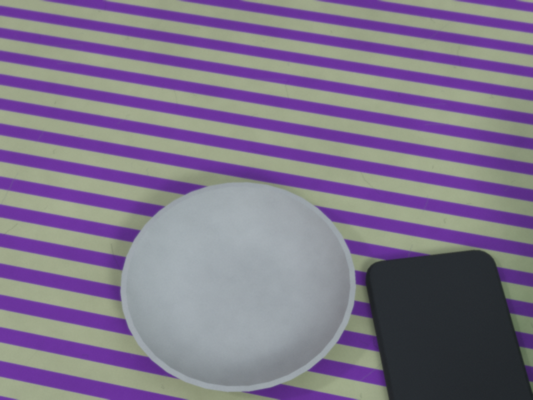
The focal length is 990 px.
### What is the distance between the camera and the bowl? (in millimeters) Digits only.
555

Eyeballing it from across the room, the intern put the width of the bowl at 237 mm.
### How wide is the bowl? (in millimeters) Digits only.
126

